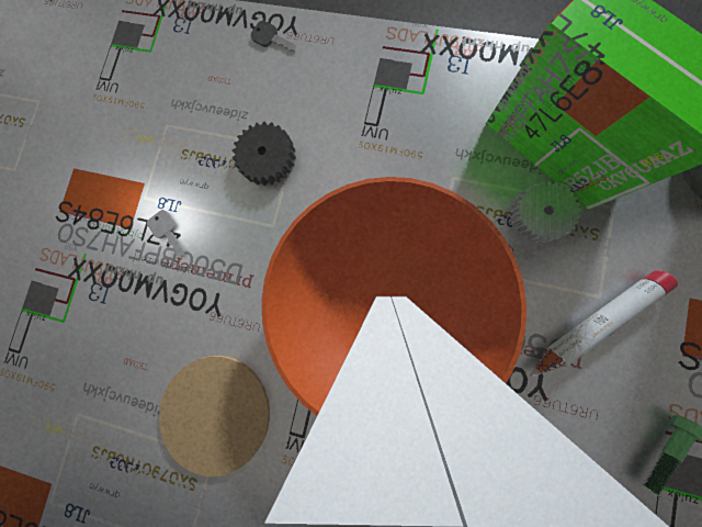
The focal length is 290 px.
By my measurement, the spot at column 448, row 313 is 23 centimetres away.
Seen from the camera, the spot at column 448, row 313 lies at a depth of 23 centimetres.
